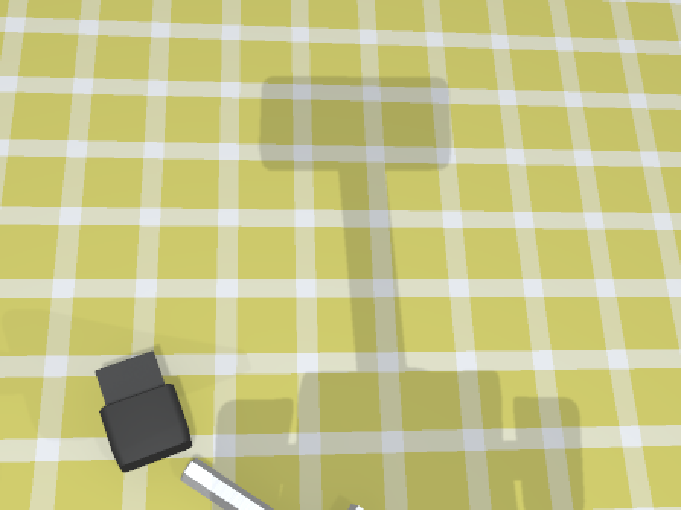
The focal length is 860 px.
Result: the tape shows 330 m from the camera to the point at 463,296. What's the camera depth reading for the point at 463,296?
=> I think there's been a mix-up: it looks like 329 mm, not 330 m.
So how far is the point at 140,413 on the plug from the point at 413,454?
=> About 95 mm.
